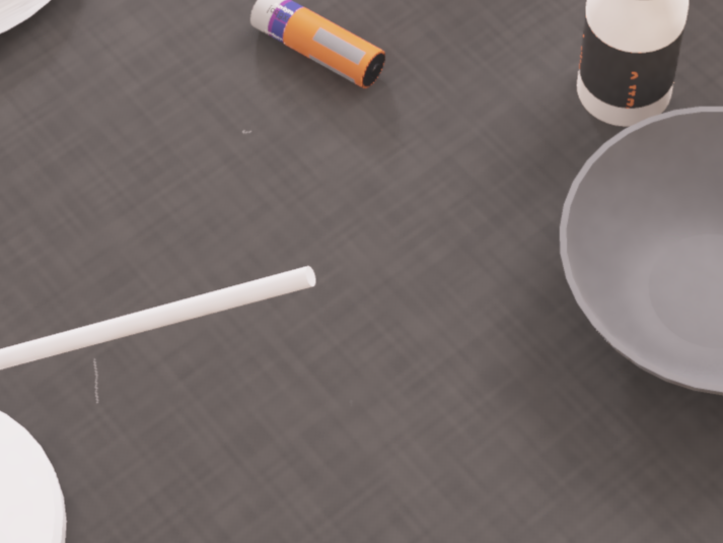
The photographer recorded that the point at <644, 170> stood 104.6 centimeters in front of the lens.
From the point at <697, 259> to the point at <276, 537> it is 29.6 centimeters.
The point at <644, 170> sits 104.6 centimeters from the camera.
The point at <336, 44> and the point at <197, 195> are 12.9 centimeters apart.
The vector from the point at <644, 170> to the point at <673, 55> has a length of 7.3 centimeters.
